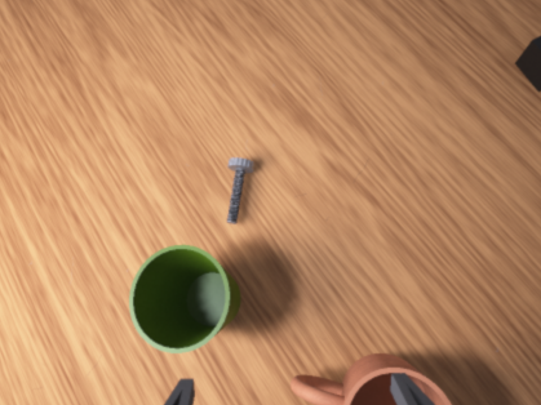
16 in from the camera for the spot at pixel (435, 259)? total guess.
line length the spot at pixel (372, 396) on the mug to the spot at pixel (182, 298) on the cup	6.8 in
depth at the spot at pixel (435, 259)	13.3 in
